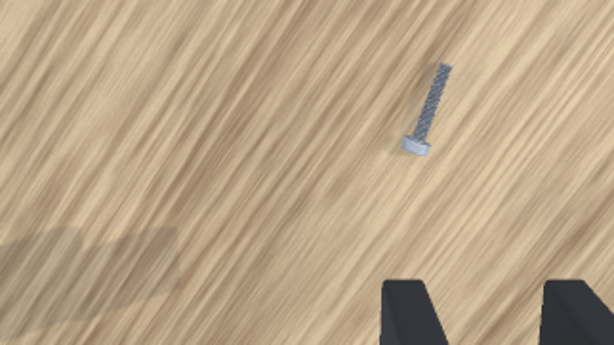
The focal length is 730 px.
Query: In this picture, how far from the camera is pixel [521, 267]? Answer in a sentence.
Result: Pixel [521, 267] has a depth from the camera of 0.213m.
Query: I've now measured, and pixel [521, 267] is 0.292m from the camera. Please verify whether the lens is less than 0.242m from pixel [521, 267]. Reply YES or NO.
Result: NO
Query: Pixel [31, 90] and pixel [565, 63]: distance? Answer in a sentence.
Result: The straight-line distance between pixel [31, 90] and pixel [565, 63] is 0.198m.
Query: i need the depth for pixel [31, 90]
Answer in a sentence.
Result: The z-distance from the camera to pixel [31, 90] is 0.264m.
